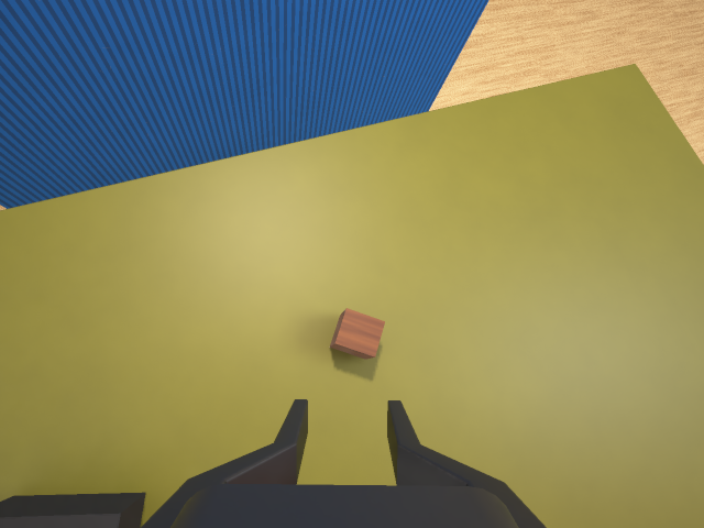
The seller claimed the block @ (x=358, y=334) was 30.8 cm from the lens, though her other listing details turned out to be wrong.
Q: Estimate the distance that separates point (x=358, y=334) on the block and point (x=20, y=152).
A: About 71.5 cm
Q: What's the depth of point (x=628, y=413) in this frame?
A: About 35.8 cm
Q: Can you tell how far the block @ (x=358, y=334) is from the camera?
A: About 29.6 cm
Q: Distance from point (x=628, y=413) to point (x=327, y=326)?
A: About 30.6 cm
